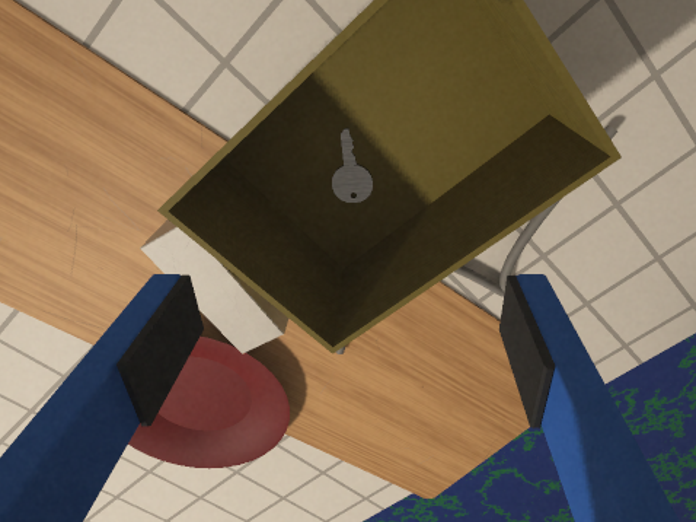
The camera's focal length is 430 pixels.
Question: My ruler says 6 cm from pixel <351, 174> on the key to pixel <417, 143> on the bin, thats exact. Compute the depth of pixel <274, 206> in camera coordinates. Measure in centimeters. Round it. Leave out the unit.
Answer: 38

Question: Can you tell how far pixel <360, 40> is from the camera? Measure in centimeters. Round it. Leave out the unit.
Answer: 31

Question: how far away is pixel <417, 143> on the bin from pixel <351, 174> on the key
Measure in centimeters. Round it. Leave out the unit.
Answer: 6

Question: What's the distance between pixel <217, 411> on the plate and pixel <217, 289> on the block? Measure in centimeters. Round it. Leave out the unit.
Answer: 22

